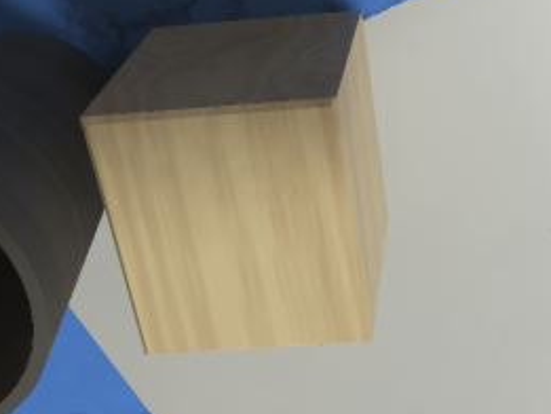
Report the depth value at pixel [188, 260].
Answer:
It's 0.221 metres away.
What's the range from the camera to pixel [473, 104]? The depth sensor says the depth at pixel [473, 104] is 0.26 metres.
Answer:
That's 0.26 metres.
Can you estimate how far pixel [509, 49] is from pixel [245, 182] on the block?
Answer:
0.082 metres
